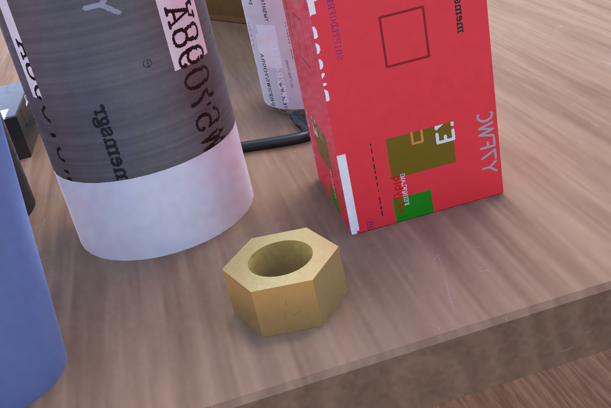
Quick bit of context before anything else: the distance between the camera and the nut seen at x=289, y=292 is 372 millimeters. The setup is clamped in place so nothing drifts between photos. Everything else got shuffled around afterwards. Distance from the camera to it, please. The camera is 372 millimeters from the nut seen at x=289, y=292.
